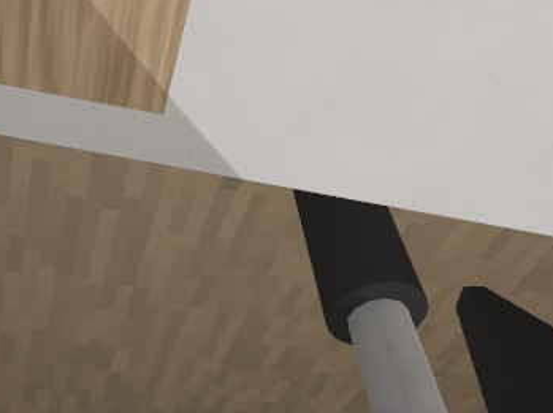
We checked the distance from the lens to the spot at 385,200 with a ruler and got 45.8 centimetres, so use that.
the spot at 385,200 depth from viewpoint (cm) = 45.8
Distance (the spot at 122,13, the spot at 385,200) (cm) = 24.1
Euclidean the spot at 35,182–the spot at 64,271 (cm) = 34.2
